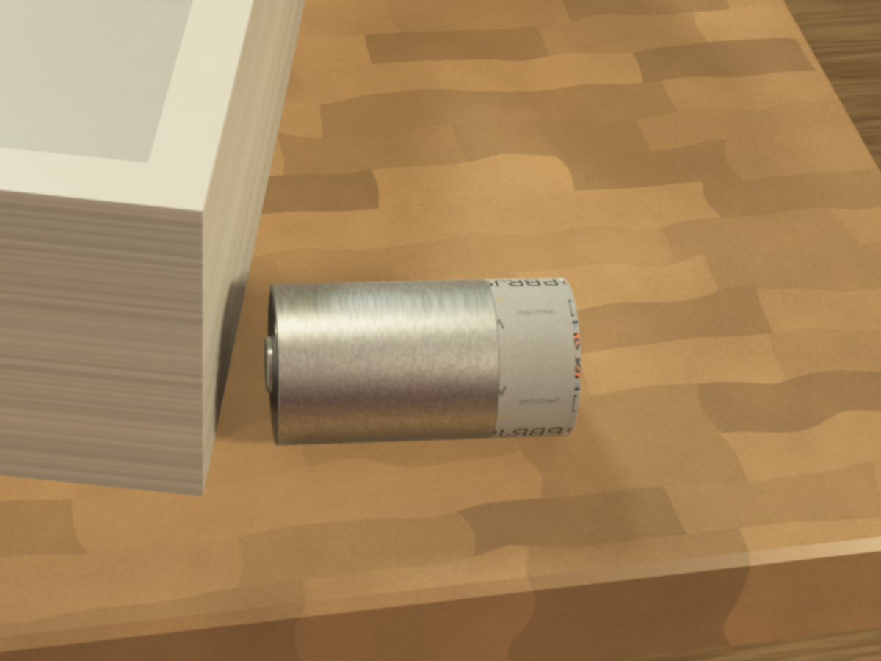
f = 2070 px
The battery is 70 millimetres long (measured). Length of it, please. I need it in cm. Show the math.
Real span ≈ 7.0 cm, as given
So the length is 7.0 cm.
